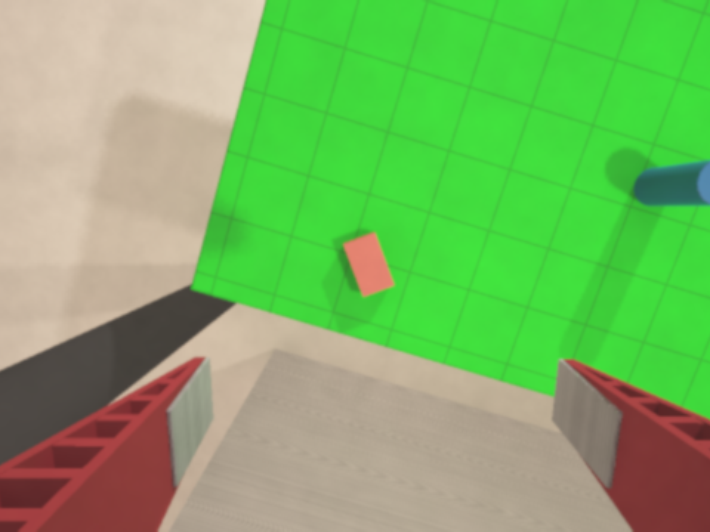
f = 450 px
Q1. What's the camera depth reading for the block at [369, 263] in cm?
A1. Relative to the camera, the block at [369, 263] sits at a depth of 29.8 cm.

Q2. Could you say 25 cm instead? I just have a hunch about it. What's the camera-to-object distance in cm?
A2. The z-distance from the camera to the block at [369, 263] is 29.8 cm.

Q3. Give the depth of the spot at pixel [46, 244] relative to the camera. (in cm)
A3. The spot at pixel [46, 244] sits 124.3 cm from the camera.

